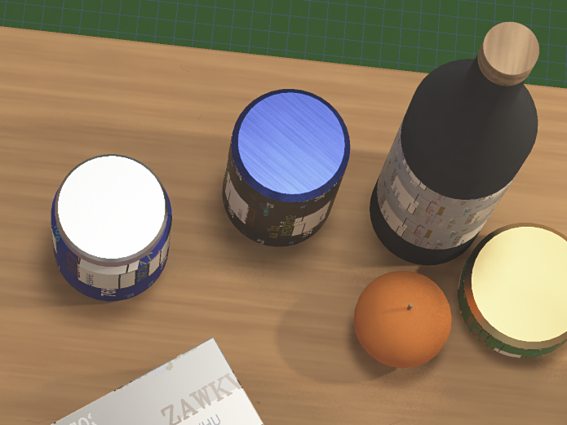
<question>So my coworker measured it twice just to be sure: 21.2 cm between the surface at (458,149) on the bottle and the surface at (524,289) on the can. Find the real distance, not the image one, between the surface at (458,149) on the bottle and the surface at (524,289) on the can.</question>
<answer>21.2 cm</answer>
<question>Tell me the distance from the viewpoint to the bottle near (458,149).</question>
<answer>~128.6 cm</answer>
